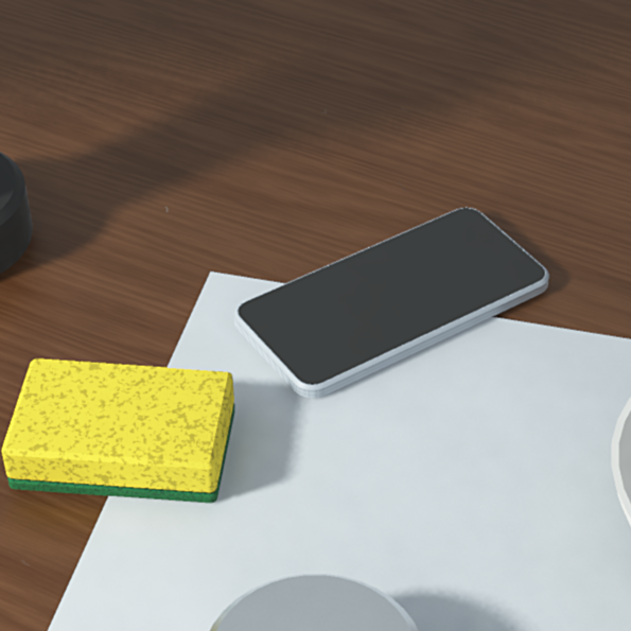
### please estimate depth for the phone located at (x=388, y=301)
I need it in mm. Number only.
808

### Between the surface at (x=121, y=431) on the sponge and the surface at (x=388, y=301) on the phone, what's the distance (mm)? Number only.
156

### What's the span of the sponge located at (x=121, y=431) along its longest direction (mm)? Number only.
94

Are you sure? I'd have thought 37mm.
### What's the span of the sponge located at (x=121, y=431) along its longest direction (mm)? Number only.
94

